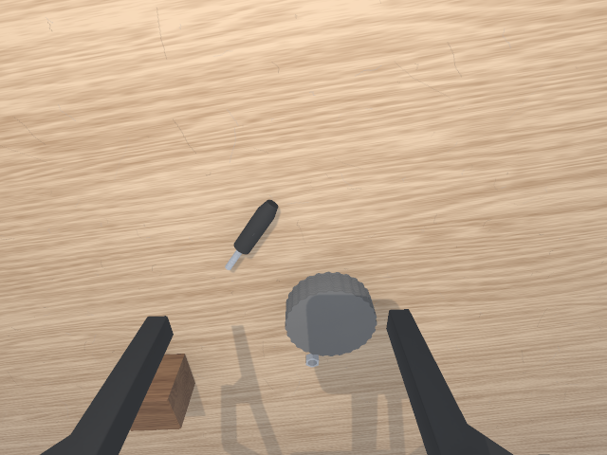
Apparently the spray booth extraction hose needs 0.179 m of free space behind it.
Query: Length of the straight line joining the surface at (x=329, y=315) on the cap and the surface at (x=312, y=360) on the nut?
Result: approximately 0.069 m
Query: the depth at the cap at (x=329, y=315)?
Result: approximately 0.187 m
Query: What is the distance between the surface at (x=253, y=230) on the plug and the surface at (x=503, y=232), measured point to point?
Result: approximately 0.147 m
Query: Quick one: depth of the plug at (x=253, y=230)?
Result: approximately 0.165 m
